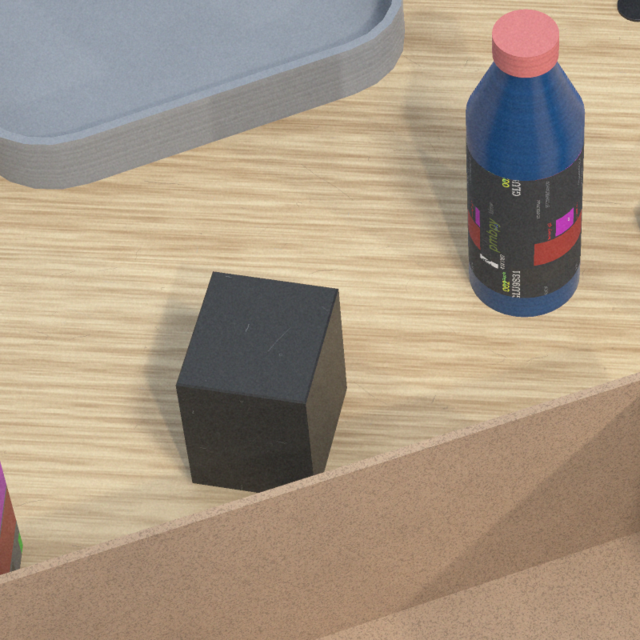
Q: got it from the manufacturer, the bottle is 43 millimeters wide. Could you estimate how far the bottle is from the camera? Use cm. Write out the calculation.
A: Physical size = 4.3 cm (as stated)
Endpoints: (466, 163), (583, 163)
Apparent size = 583 - 466 = 117 px
Focal length ≈ 2560 px
Depth = focal length * physical size / apparent size = 2560 * 4.3 / 117 = 94.1 cm
